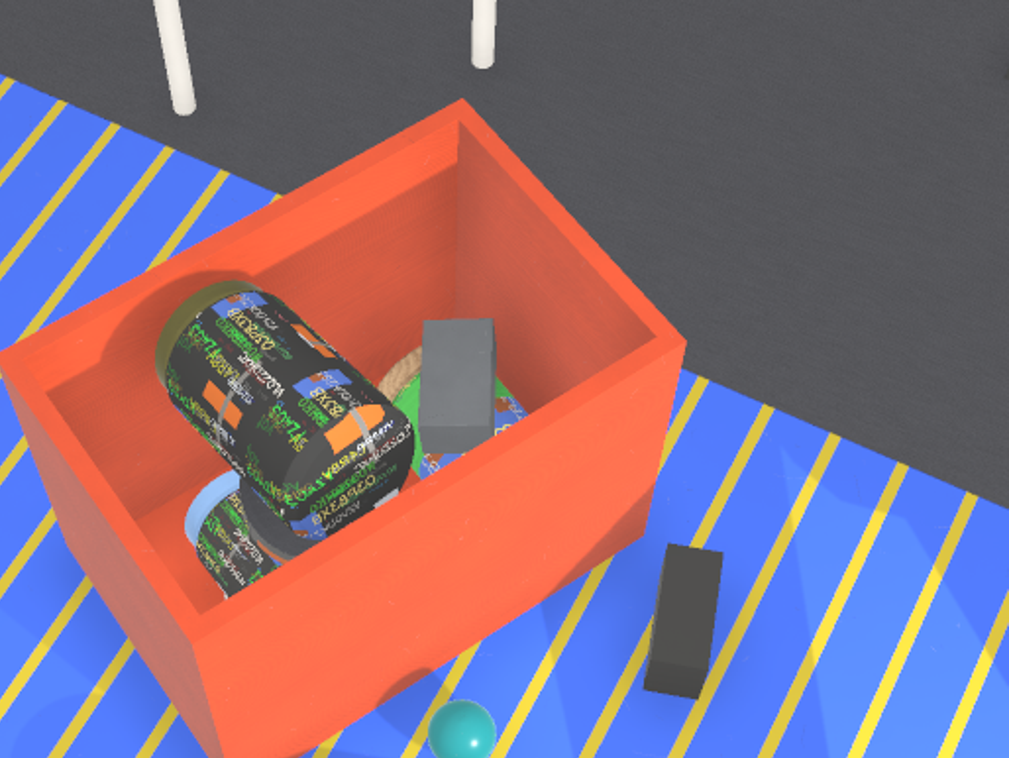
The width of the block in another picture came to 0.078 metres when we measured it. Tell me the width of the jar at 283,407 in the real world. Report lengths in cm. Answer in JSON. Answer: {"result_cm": 7.9}
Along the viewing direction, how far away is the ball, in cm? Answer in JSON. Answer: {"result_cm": 103.7}
